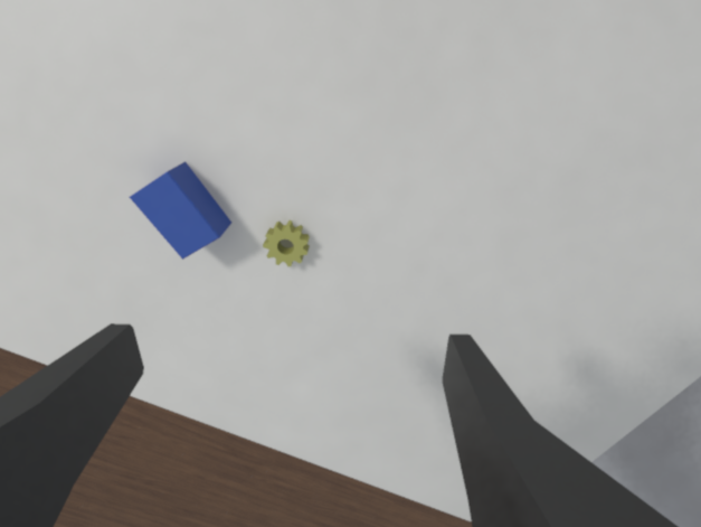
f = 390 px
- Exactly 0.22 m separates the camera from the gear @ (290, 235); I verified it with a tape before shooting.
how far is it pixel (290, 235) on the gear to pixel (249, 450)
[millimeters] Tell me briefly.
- Straight-line distance, pixel (290, 235) on the gear to pixel (249, 450): 1558 mm.
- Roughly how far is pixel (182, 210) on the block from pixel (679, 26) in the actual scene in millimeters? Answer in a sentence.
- The direct distance between pixel (182, 210) on the block and pixel (679, 26) works out to 251 mm.
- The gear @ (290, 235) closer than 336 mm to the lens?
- Yes.
